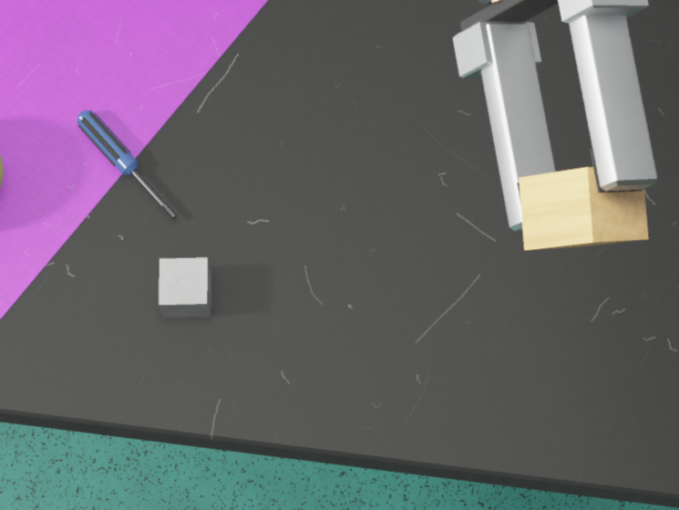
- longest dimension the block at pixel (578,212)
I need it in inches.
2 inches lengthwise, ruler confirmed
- 2 inches
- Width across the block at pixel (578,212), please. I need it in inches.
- Approx. 1 inch
